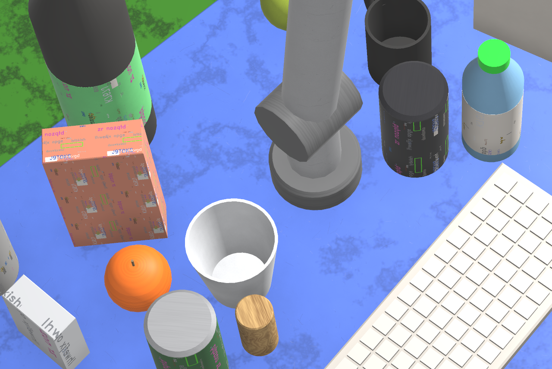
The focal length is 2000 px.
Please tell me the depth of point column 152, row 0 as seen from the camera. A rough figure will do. about 3.2 m
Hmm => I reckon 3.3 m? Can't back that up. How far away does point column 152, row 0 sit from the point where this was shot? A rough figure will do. about 3.2 m
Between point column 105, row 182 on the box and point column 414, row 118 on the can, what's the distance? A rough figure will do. about 0.3 m
